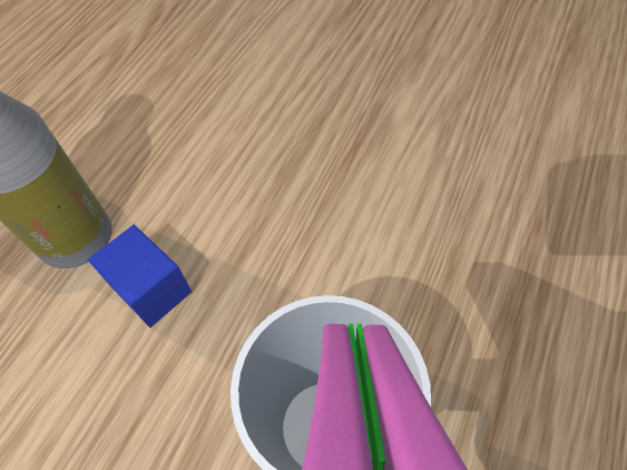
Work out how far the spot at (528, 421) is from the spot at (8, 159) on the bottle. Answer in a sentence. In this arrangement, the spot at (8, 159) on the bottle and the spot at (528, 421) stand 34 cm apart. I get 34 cm.
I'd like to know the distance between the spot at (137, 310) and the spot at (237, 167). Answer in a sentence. It comes to 15.3 cm.
